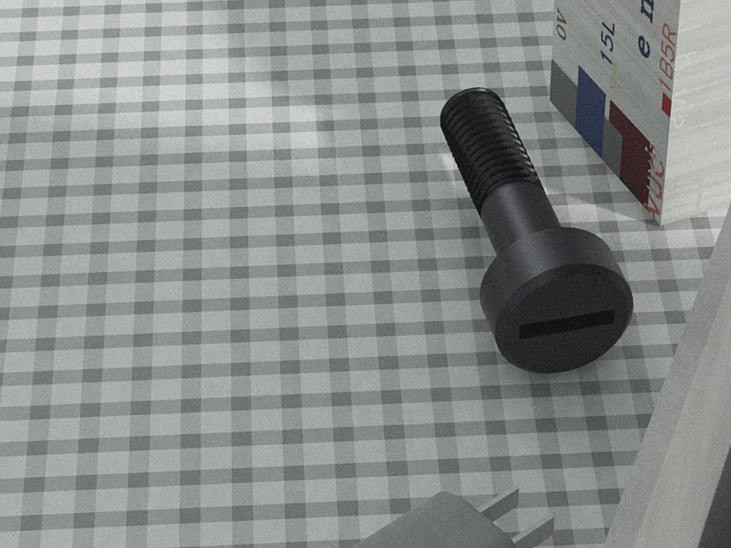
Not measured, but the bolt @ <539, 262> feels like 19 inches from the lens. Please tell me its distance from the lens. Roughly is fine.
24 inches.

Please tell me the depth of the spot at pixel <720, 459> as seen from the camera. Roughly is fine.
18 inches.

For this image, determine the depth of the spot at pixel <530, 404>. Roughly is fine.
25 inches.

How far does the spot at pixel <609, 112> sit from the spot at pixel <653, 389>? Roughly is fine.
4 inches.

